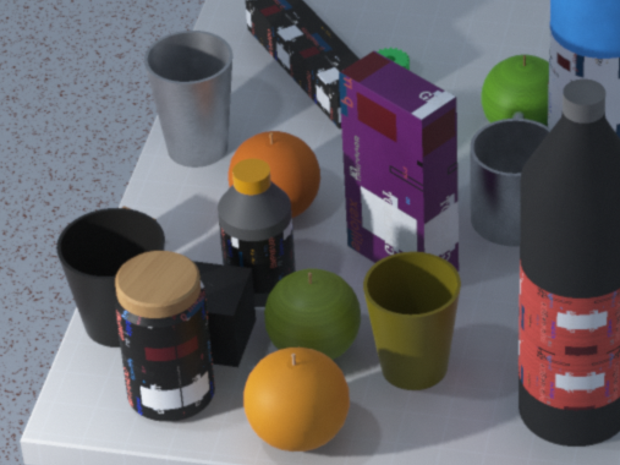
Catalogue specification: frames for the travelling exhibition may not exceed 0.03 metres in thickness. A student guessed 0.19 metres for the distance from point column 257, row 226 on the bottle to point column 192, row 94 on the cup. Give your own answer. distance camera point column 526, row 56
2.18 metres
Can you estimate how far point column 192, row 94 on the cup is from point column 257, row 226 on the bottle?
0.18 metres
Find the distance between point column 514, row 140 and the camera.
2.11 metres
